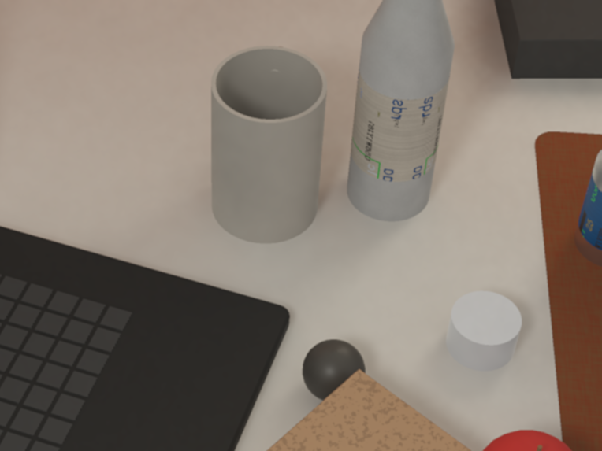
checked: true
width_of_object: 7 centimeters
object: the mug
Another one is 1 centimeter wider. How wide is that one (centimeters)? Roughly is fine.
8 centimeters
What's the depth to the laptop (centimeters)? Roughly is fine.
84 centimeters
